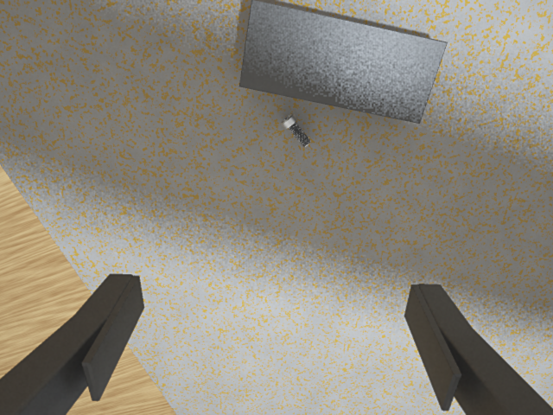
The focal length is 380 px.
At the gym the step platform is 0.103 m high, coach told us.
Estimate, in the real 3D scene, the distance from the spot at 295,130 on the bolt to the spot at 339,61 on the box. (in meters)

0.075 m

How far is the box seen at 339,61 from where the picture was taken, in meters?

0.309 m

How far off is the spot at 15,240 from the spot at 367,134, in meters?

1.182 m

